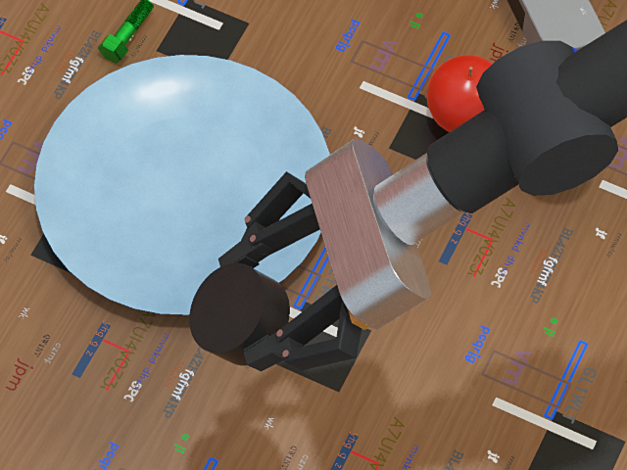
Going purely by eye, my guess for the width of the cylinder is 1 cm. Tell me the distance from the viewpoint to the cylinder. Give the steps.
Physical size ≈ 6.0 cm
Edge pixels: (201, 346), (269, 277)
Size in the image = √((269 - 201)² + (346 - 277)²) = 97 px
Focal length ≈ 2280 px
Distance from the camera = focal length · physical size / size in the image = 2280 · 6.0 / 97 = 141.0 cm
